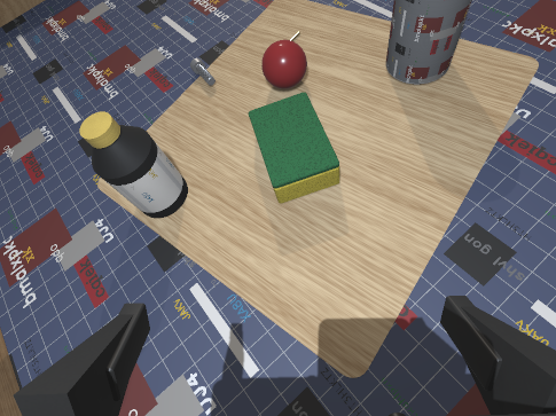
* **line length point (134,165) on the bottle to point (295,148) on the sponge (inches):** 6.1
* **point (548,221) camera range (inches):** 12.1
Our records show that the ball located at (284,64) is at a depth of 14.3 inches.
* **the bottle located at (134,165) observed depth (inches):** 11.1
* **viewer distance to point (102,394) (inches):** 3.2
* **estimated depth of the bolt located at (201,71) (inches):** 16.8
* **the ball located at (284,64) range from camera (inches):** 14.3
